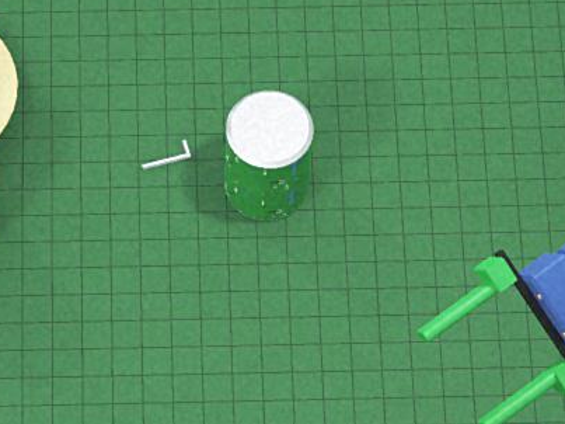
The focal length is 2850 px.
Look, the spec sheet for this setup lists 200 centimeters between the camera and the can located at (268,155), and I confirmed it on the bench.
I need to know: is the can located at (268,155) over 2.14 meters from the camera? no
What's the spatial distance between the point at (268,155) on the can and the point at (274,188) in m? 0.04
